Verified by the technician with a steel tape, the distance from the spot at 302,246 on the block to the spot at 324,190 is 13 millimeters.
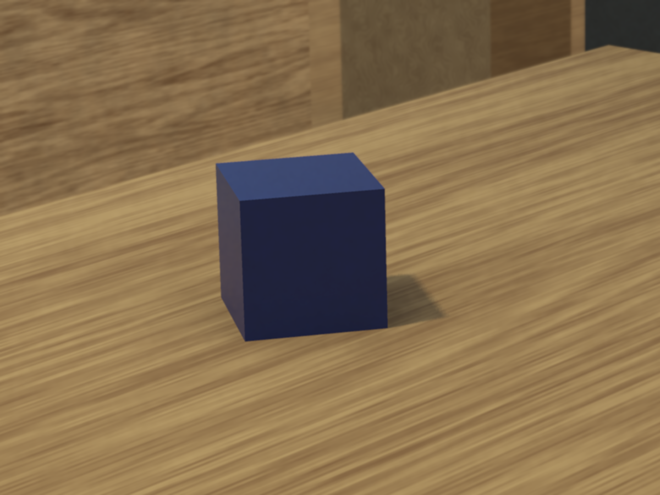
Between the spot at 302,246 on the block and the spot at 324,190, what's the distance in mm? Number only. 13
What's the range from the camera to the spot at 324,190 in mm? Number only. 528
